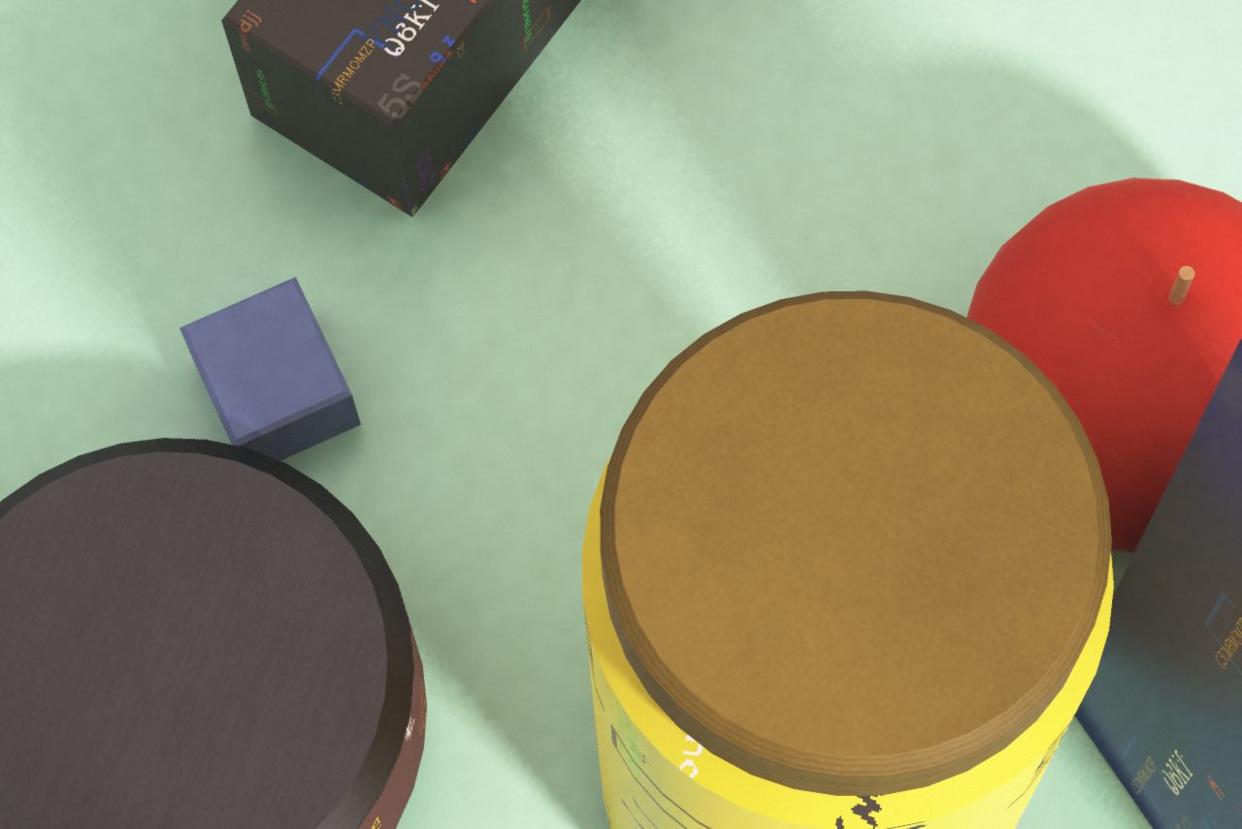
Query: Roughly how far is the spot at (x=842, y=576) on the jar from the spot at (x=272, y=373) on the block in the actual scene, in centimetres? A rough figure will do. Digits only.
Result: 17
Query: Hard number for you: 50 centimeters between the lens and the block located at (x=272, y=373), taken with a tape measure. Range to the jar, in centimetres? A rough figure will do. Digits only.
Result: 35
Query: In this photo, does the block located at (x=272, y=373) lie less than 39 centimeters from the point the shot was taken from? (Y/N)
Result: N.
